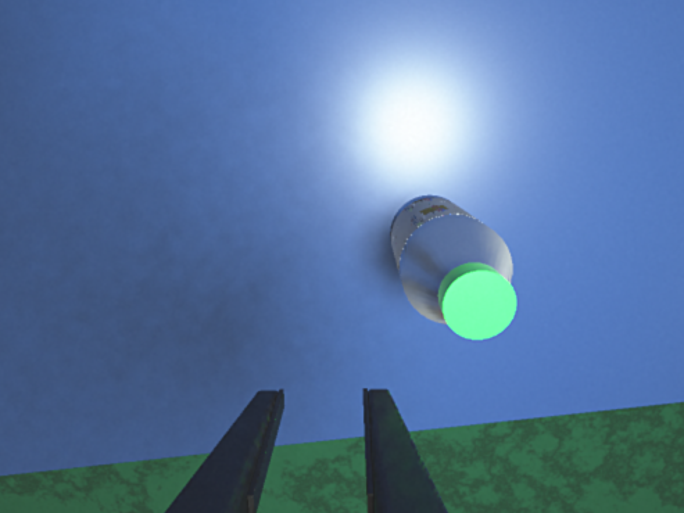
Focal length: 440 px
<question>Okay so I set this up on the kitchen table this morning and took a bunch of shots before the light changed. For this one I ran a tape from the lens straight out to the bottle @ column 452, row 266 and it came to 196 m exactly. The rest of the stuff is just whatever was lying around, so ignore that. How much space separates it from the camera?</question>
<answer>Roughly 196 mm. The 196 m figure must have the wrong number or unit.</answer>
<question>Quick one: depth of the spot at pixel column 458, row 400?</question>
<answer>I'd estimate 360 mm.</answer>
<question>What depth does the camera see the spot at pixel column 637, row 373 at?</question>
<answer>Depth: 347 mm.</answer>
